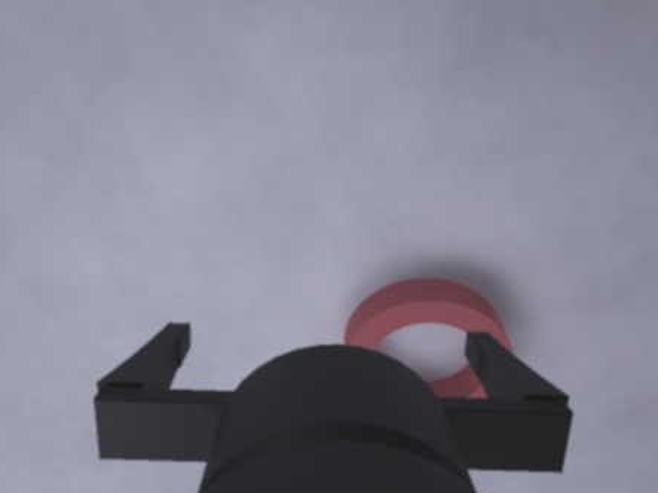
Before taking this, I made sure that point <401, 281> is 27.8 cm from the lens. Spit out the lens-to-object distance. 27.8 cm
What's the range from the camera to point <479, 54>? 20.9 cm
